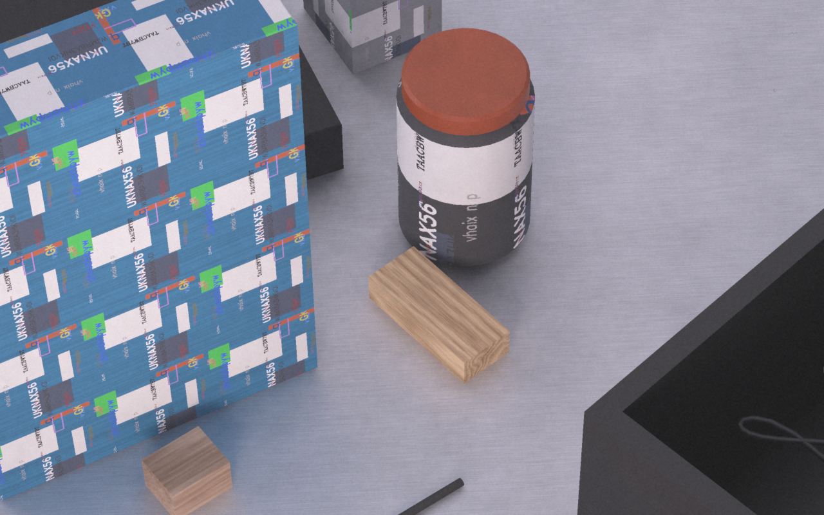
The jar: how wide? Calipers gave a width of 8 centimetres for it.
8 centimetres
